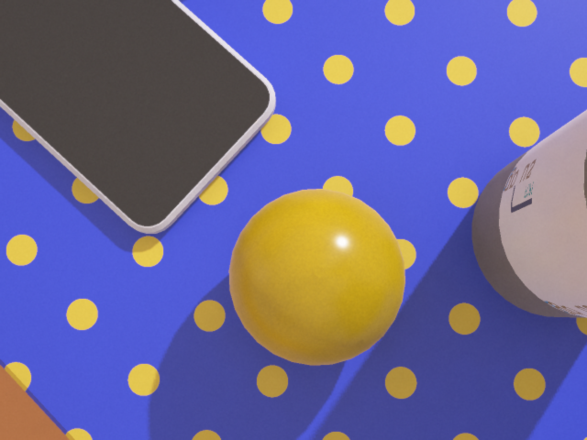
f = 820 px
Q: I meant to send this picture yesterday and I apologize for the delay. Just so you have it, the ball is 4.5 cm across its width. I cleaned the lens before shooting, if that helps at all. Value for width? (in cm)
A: 4.5 cm
